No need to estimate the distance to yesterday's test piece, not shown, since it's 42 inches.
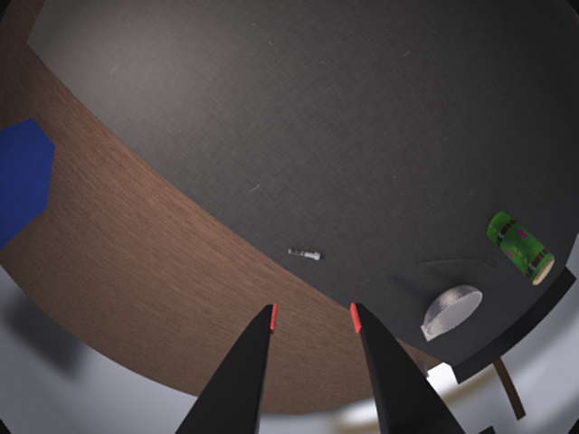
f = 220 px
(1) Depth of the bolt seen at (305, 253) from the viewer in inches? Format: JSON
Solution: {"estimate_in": 10}
